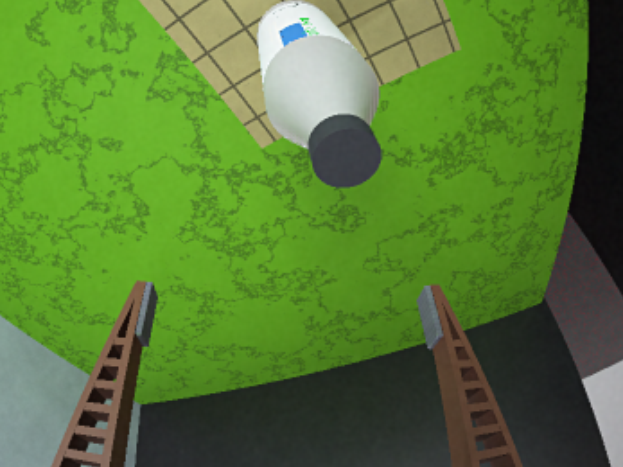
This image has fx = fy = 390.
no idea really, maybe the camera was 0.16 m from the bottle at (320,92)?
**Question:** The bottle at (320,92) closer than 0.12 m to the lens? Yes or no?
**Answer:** no

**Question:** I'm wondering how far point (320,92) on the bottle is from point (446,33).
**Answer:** about 0.22 m

